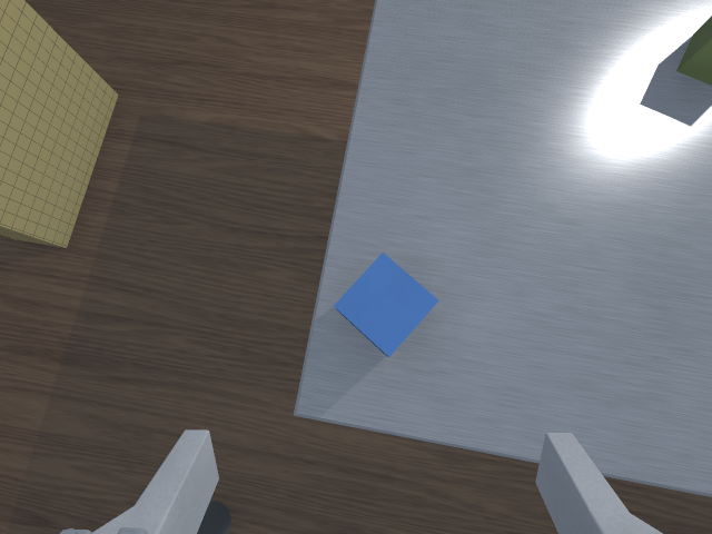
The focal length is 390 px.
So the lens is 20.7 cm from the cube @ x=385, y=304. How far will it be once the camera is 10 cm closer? 10.7 cm
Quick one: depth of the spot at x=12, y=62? ~85.4 cm
